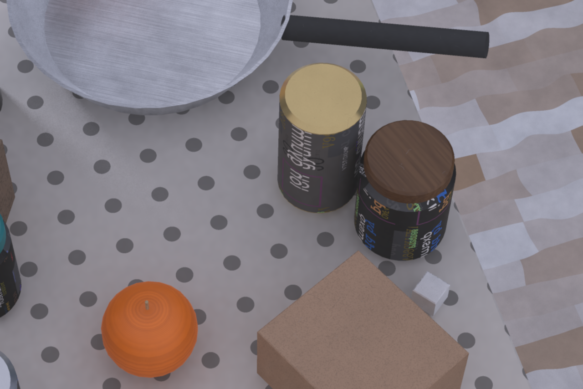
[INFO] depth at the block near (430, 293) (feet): 4.2
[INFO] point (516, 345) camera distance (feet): 7.1
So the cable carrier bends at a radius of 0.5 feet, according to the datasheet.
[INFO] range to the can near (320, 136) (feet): 4.1
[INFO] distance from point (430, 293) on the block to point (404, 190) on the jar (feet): 0.3
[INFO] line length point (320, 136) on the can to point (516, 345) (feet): 3.2
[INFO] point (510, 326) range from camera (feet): 7.1
